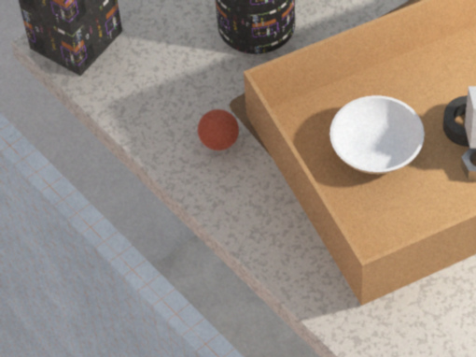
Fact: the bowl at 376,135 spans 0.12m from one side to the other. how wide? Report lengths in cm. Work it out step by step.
Actual size ≈ 12.0 cm (your figure)
So the width is 12.0 cm.
